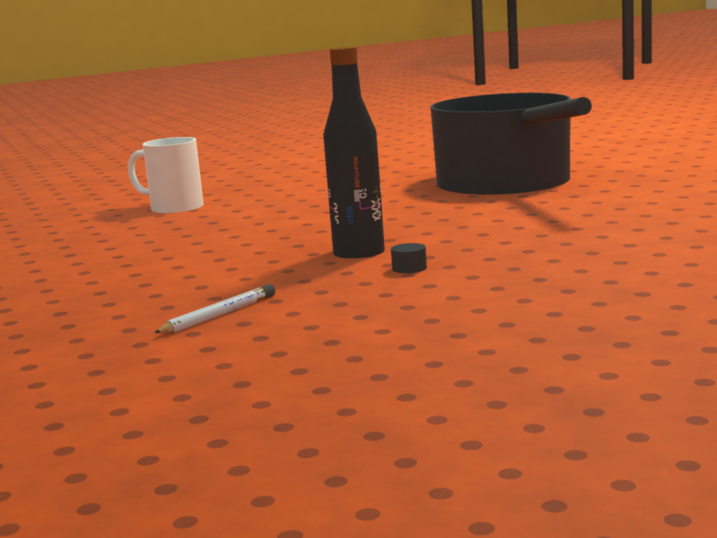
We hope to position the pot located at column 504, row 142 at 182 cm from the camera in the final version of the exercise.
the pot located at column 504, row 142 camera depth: 145 cm
